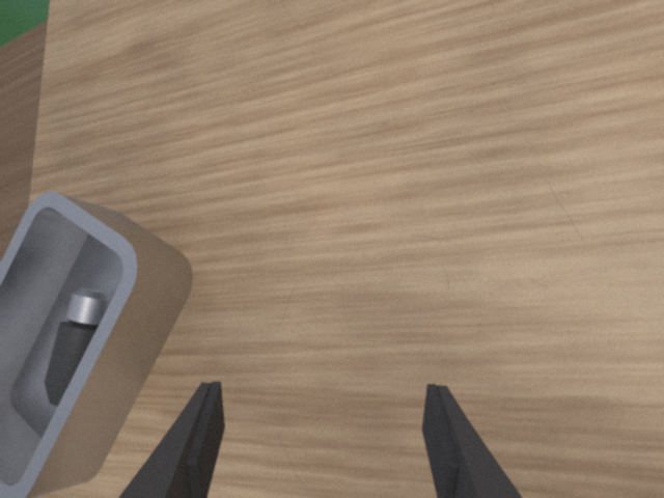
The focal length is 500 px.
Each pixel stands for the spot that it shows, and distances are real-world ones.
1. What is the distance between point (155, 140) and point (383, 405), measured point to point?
143 mm
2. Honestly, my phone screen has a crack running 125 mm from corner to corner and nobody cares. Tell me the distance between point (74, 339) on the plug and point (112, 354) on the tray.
23 mm
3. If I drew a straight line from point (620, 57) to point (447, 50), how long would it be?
51 mm
